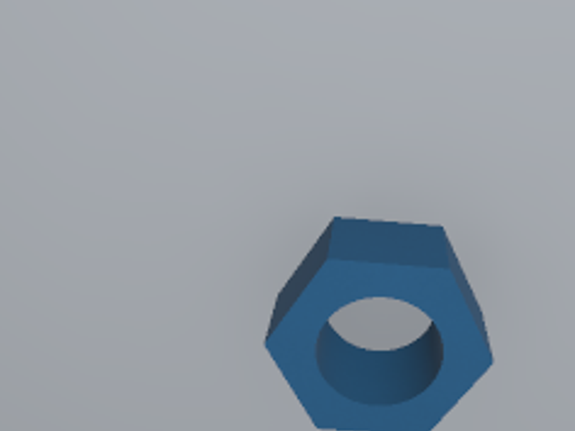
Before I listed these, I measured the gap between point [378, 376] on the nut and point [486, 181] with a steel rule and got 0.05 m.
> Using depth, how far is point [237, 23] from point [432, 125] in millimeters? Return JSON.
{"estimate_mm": 44}
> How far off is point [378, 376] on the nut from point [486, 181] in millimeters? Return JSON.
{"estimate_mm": 50}
